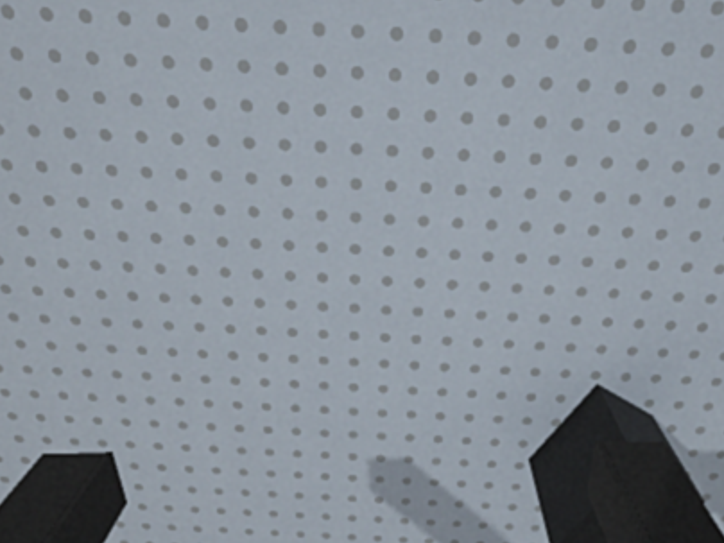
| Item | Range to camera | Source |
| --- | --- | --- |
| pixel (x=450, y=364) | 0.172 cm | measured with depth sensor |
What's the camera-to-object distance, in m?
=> About 0.172 meters, going by the photo. Is 0.172 cm a typo?
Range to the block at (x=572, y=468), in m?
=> about 0.159 meters
